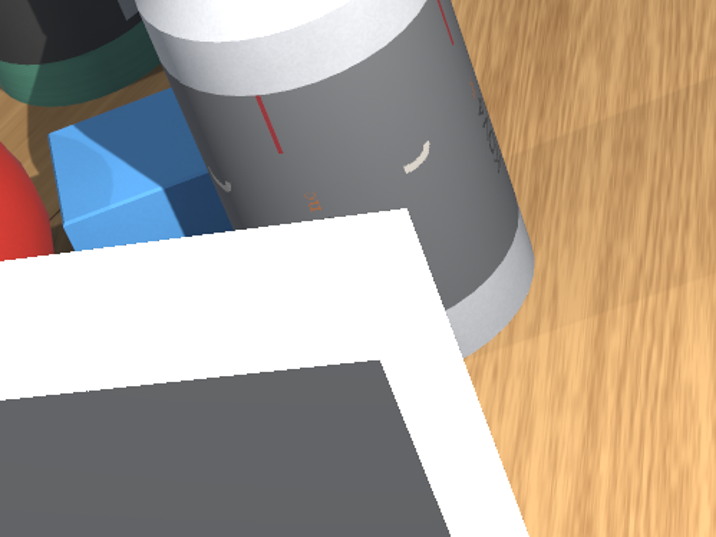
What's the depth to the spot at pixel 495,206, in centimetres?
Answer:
51.7 cm
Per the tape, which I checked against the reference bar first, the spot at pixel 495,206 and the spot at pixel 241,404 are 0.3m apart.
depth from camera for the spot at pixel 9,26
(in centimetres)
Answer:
62.3 cm
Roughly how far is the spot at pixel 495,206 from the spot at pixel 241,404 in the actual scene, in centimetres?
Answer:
30 cm
